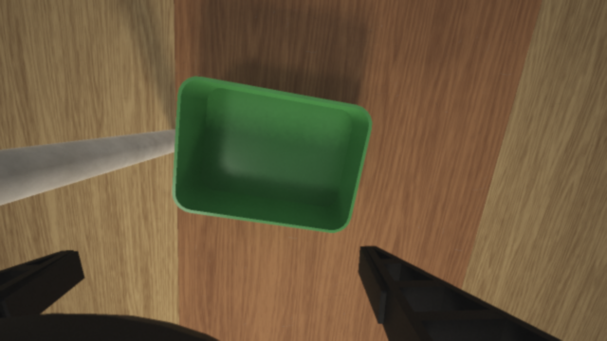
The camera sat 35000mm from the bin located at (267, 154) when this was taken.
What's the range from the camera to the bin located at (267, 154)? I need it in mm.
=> That 35000mm doesn't fit this picture. I'd estimate 369mm.
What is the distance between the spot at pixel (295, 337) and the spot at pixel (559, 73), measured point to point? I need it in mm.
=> around 1521mm
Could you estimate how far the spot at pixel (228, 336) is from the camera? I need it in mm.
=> around 445mm
